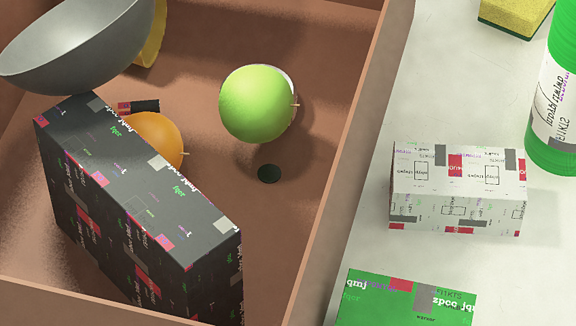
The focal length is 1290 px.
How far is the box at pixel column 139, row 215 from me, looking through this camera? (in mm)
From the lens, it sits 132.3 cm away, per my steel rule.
1323 mm

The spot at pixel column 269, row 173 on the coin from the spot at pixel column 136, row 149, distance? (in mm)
268 mm

